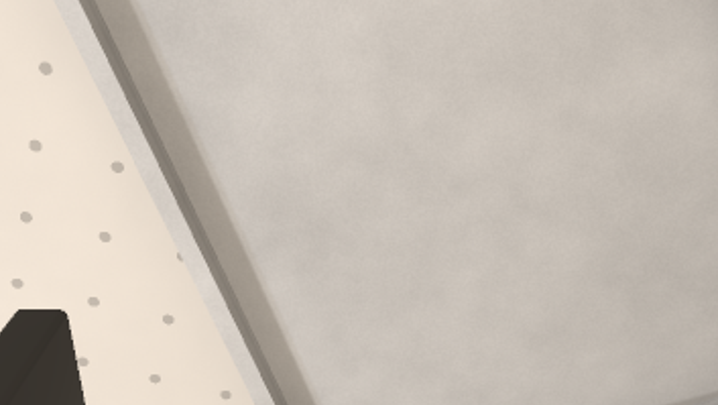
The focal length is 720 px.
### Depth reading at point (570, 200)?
about 21.5 centimetres

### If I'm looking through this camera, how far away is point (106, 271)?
about 23 centimetres

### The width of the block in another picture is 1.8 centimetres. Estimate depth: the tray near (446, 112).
about 20.4 centimetres

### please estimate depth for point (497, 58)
about 19.7 centimetres

